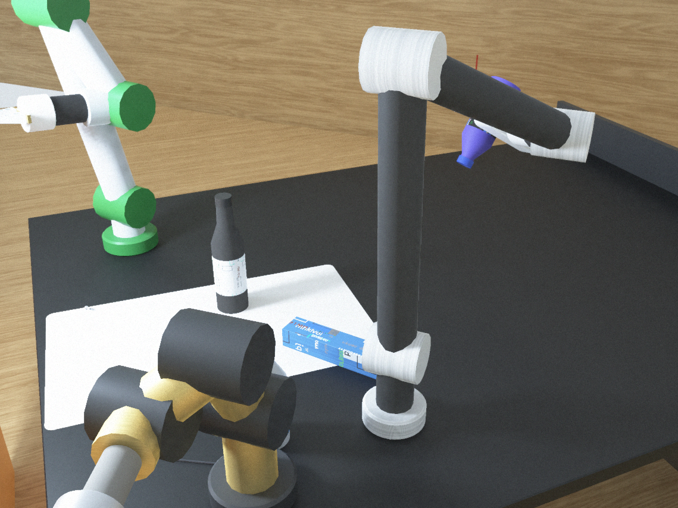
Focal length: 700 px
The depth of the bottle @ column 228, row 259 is 1269 mm.
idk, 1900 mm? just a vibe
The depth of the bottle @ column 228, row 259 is 1269 mm.
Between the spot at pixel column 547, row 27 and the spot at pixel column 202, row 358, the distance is 3596 mm.
